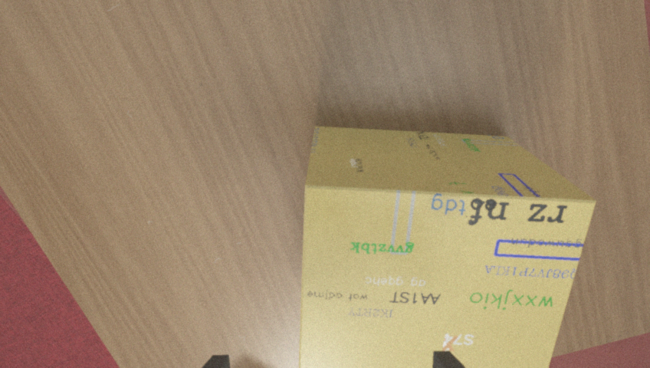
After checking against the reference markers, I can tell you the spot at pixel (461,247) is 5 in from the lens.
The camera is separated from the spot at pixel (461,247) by 5 in.
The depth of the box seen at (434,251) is 5 in.
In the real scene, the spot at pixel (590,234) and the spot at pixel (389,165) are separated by 5 in, point to point.
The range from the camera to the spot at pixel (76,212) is 8 in.
